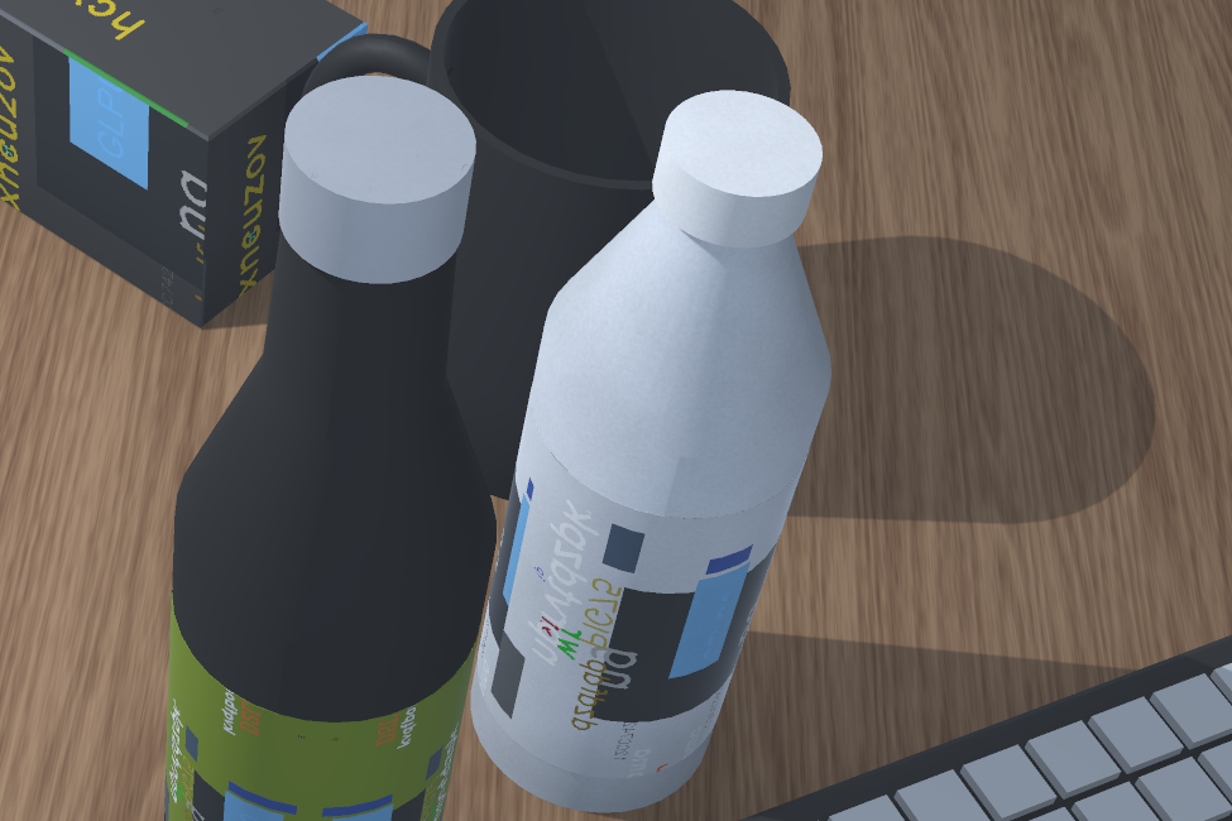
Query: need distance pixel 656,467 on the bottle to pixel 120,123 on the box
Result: 8.6 inches.
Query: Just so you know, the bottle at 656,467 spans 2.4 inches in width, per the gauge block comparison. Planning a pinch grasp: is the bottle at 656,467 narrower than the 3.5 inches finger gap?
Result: Yes.
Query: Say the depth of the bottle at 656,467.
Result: 19.6 inches.
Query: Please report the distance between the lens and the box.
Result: 26 inches.
